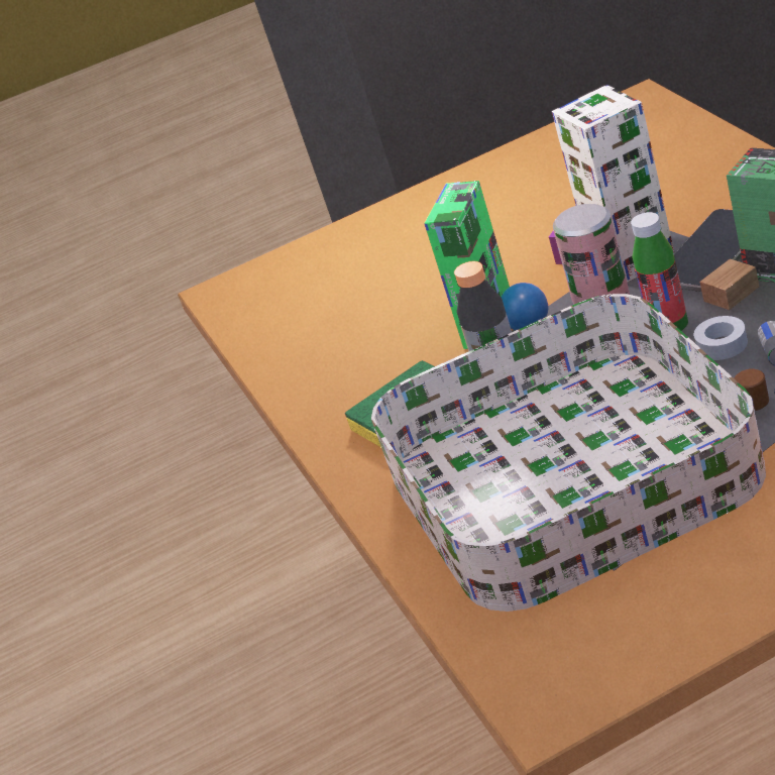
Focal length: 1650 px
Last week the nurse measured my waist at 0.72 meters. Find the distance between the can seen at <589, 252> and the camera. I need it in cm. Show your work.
Actual size ≈ 10.4 cm
Endpoints: (577, 205), (600, 295)
Size in the image = √((600 - 577)² + (295 - 205)²) = 93 px
Distance from the camera = focal length × actual size / size in the image = 1650 × 10.4 / 93 = 184.5 cm
